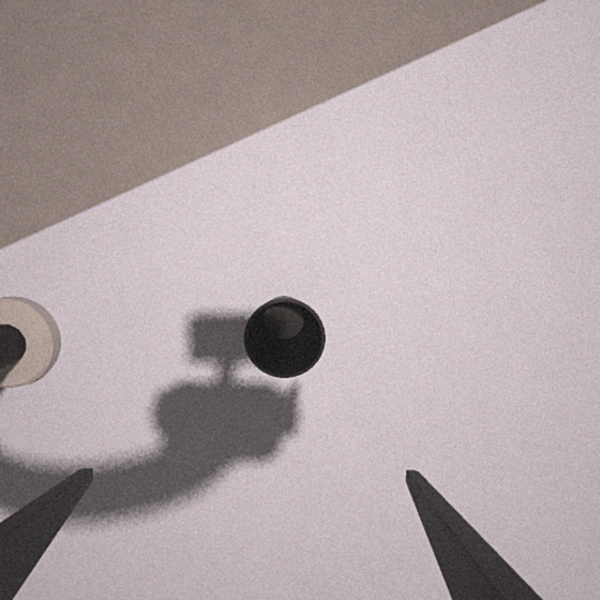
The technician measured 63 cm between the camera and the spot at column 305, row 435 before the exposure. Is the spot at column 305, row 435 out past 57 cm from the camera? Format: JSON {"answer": true}
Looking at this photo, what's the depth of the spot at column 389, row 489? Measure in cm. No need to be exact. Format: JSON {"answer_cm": 65}
